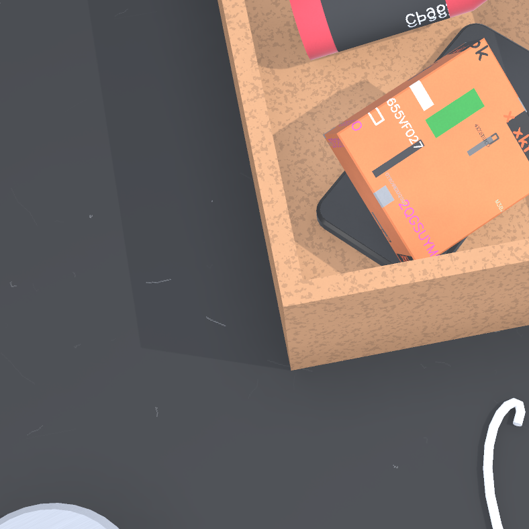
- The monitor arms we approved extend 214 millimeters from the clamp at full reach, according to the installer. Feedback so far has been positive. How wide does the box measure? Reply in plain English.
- Around 88 millimeters across.
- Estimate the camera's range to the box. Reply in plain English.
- Close to 701 millimeters.
